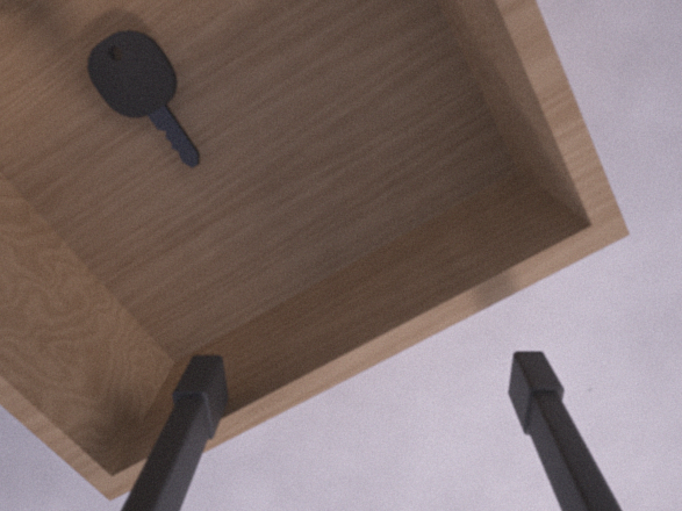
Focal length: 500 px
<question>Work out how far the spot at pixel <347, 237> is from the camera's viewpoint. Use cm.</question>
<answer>Estimated at 16.8 cm.</answer>
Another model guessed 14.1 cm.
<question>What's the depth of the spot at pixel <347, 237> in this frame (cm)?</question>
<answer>Its depth is about 16.8 cm.</answer>
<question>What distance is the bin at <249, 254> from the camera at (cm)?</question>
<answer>17.1 cm.</answer>
